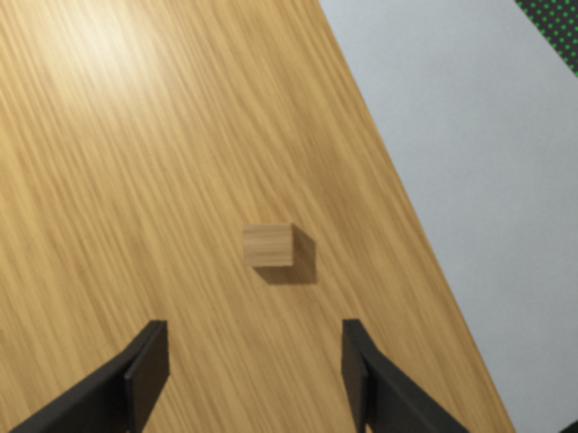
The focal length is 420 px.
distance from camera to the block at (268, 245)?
297mm
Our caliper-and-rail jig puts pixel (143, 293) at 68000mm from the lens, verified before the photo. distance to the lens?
That 68000mm doesn't fit this picture. I'd estimate 324mm.
